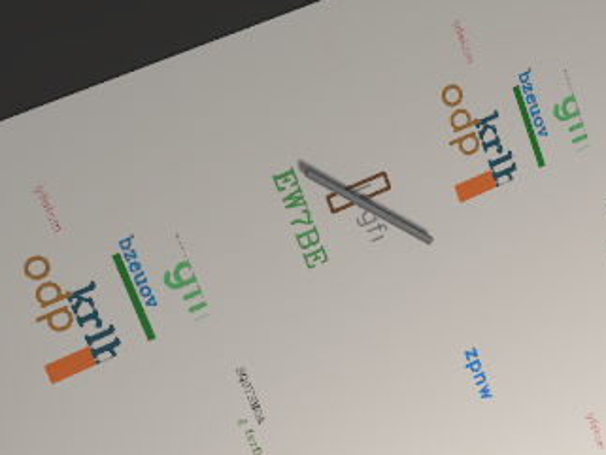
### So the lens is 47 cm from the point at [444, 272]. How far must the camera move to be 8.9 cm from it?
38.1 cm.

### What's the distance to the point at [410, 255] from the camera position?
Around 46.5 cm.

